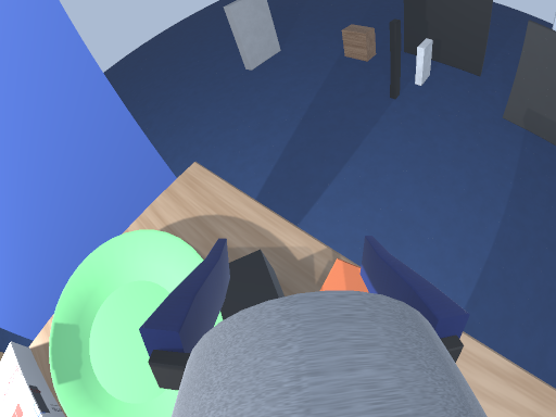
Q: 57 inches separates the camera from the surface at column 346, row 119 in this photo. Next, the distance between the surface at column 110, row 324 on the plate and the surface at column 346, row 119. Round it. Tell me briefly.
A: 57 inches
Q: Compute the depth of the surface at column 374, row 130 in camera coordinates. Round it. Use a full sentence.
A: The camera is 54 inches from the surface at column 374, row 130.
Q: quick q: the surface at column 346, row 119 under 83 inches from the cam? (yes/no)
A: yes
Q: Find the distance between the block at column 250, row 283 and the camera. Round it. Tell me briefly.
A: 7 inches.
